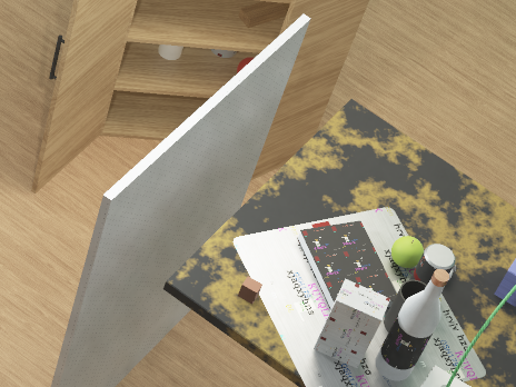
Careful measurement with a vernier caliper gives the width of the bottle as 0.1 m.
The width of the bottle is 0.1 m.
